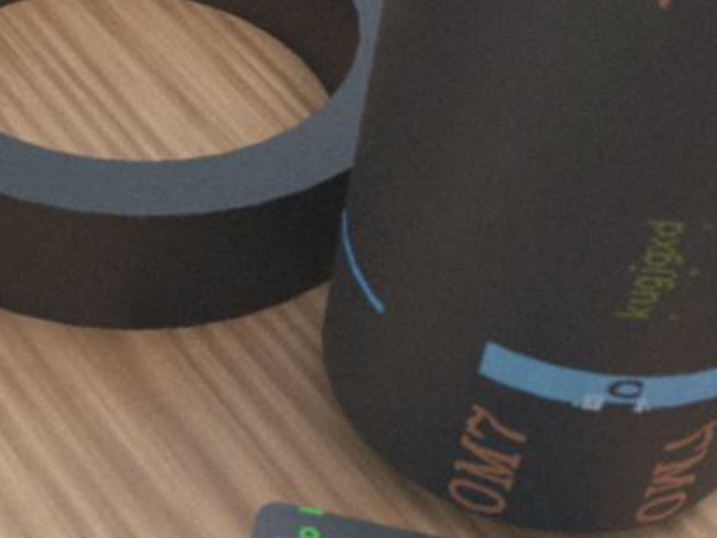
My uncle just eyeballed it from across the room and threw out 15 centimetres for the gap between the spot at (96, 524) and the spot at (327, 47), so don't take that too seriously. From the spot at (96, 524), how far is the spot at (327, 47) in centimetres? Around 10.7 centimeters, point to point.
